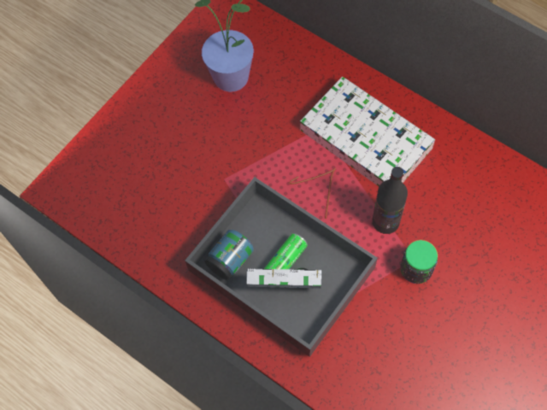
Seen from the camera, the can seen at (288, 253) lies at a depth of 2.23 m.
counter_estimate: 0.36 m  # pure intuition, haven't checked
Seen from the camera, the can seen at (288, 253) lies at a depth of 2.23 m.
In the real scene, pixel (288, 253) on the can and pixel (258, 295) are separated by 0.14 m, point to point.
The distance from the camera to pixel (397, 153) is 2.35 m.
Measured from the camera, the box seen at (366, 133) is 2.37 m away.
